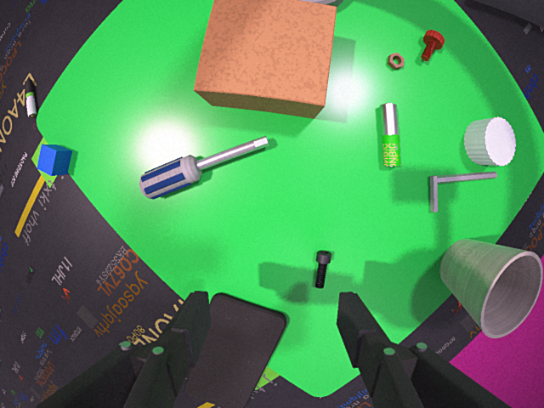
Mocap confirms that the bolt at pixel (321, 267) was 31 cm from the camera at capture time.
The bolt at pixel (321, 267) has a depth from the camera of 31 cm.
